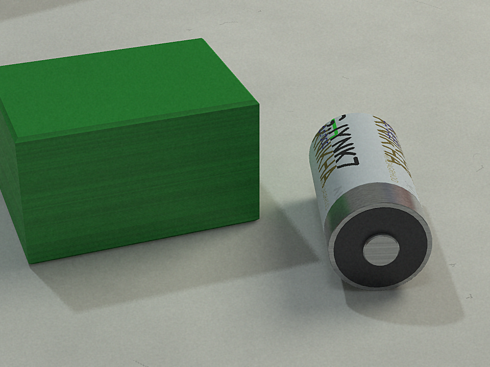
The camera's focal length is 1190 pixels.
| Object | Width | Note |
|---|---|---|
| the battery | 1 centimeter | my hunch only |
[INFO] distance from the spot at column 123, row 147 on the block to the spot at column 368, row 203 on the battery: 6.4 centimeters
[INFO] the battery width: 2.5 centimeters
